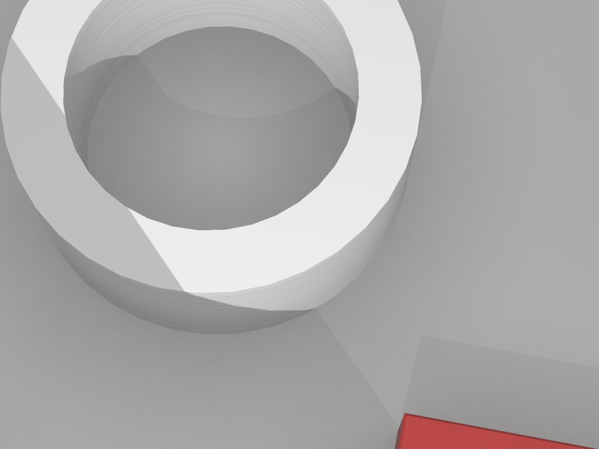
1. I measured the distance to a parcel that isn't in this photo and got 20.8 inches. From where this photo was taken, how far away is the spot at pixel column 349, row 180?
Around 15.7 inches.
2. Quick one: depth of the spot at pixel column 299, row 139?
Around 17.9 inches.
